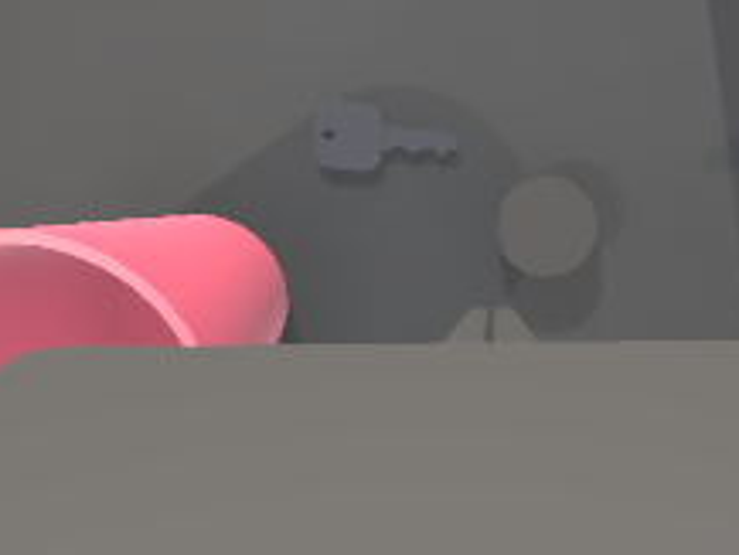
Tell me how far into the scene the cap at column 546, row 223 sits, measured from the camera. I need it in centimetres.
23 centimeters.
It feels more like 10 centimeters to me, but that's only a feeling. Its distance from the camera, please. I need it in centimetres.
23 centimeters.
